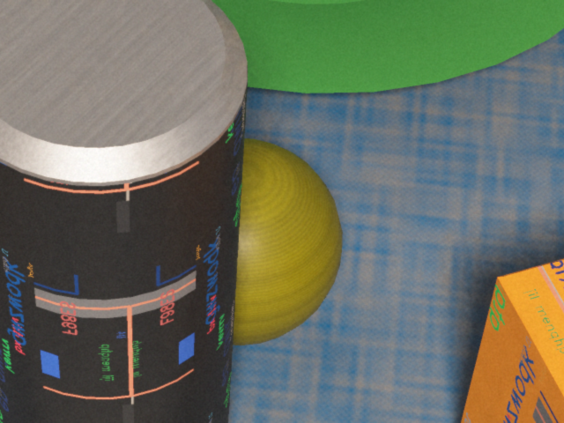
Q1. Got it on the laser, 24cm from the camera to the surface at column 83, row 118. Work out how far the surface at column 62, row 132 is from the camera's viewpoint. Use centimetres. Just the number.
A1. 23.8

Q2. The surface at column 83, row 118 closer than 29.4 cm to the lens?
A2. Yes

